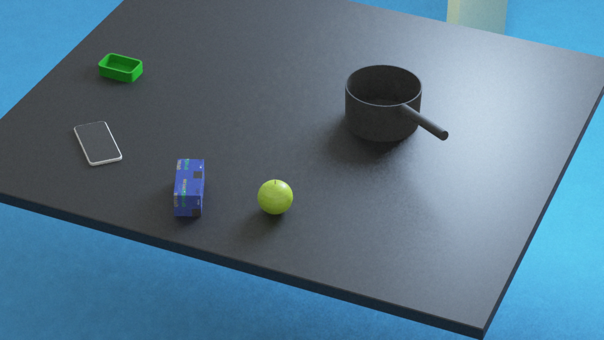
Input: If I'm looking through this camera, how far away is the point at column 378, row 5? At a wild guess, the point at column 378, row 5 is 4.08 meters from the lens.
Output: 5.26 meters.
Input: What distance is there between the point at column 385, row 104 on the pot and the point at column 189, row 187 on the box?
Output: 0.58 meters.
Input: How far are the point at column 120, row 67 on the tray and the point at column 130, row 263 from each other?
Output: 0.69 meters.
